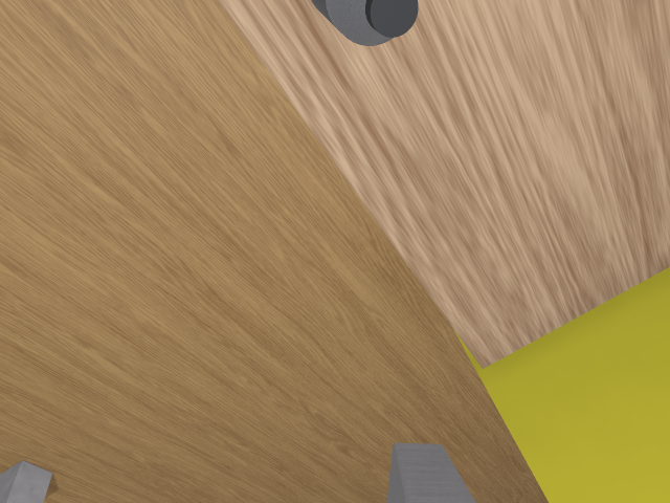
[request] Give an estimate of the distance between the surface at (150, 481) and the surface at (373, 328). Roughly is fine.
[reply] 123 cm
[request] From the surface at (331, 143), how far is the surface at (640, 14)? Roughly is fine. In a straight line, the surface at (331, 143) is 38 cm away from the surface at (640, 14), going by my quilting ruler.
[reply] 38 cm
